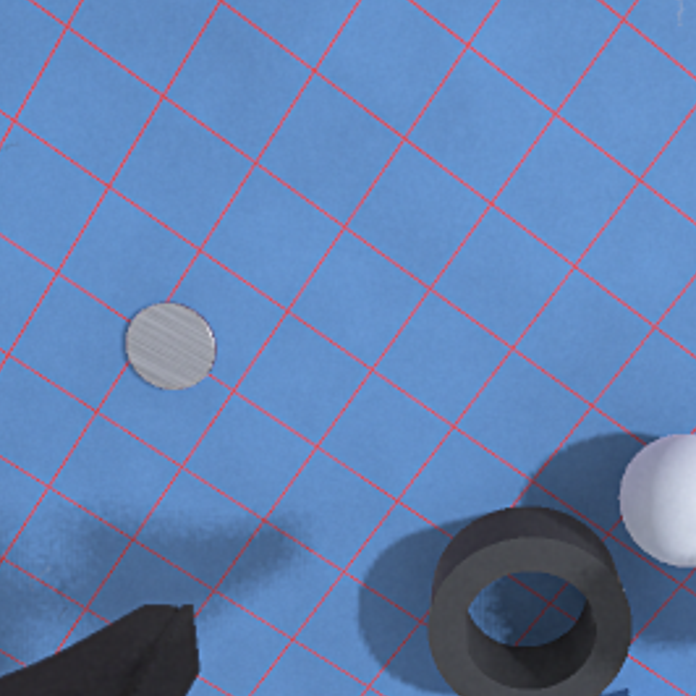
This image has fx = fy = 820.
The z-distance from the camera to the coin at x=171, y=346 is 206mm.
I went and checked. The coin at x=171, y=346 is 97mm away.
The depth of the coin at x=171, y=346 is 97mm.
